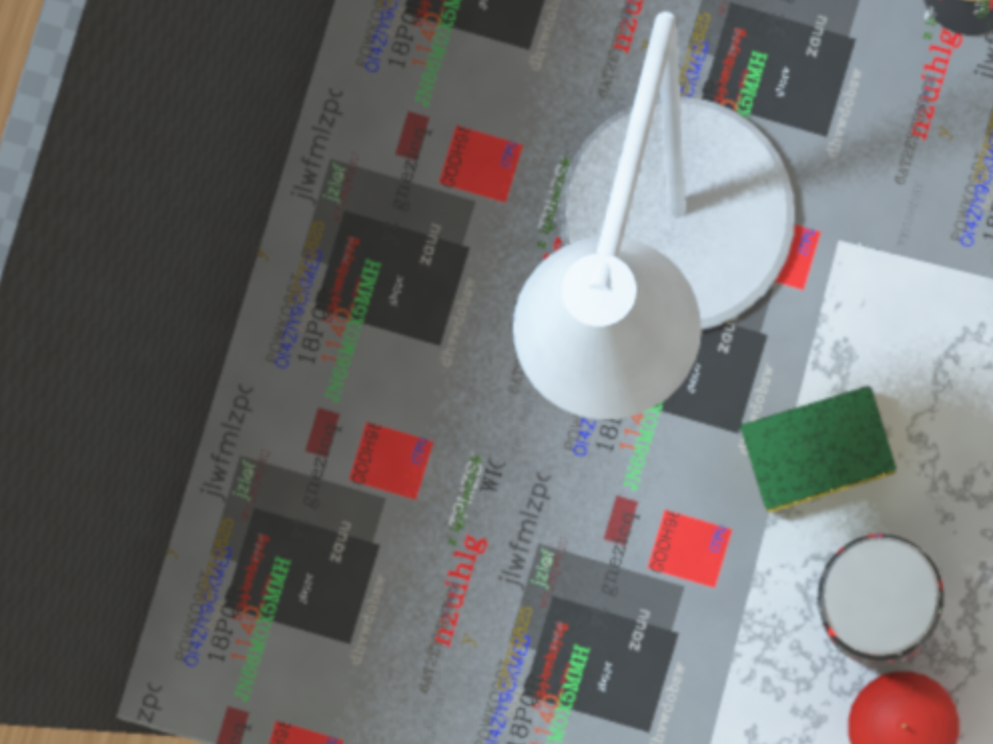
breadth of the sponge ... 0.06 m.
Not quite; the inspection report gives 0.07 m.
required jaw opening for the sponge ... 0.07 m.
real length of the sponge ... 0.11 m.
